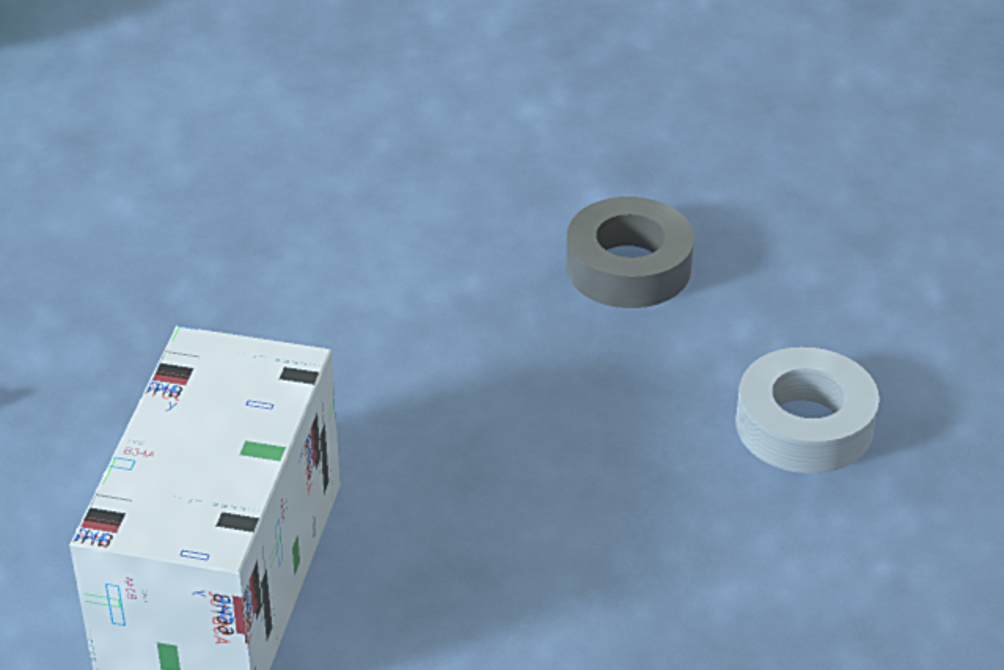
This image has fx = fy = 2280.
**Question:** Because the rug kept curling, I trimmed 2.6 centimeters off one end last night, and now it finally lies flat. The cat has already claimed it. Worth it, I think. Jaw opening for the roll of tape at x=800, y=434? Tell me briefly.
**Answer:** It's about 5.9 centimeters across.

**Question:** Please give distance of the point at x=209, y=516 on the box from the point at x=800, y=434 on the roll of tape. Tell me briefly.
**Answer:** Roughly 26.6 centimeters.

